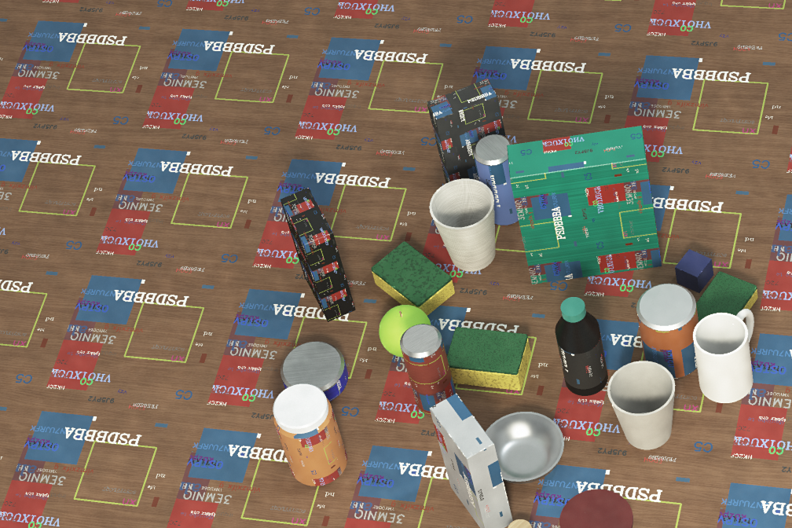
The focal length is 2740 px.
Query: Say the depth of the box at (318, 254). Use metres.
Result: 3.54
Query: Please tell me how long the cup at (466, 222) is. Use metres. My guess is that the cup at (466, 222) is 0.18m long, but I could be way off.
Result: 0.12
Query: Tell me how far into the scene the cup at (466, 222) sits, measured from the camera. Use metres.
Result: 3.66
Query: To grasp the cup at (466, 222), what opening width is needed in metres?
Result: 0.08
